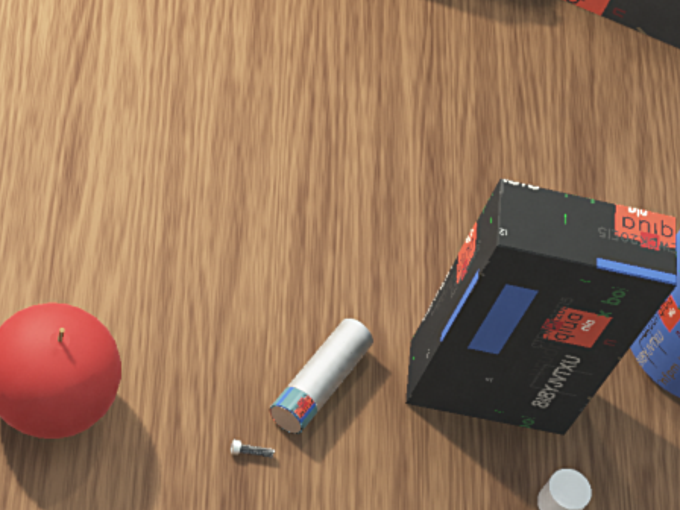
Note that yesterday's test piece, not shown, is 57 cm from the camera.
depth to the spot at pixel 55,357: 90 cm
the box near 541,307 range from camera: 91 cm
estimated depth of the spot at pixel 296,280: 103 cm
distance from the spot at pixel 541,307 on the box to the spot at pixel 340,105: 25 cm
